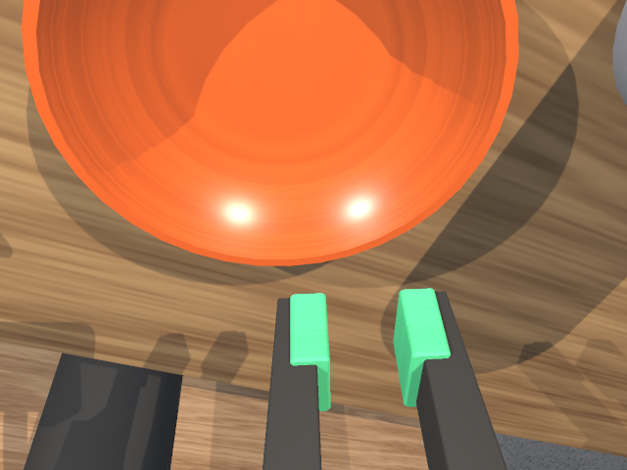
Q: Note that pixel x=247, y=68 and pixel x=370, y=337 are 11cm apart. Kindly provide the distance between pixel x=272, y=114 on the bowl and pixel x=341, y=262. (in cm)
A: about 5.7cm
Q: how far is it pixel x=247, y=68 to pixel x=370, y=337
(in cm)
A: 11cm
